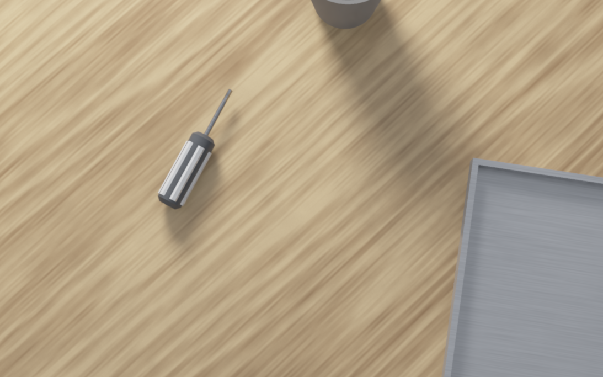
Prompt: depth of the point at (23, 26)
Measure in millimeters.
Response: 689

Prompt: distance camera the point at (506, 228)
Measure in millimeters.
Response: 653

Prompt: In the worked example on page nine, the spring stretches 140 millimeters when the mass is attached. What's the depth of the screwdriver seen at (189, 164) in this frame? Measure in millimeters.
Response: 648

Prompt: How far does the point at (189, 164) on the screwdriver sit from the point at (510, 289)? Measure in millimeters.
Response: 258

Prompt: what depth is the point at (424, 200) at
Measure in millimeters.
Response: 661

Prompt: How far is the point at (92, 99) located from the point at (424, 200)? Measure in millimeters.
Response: 271

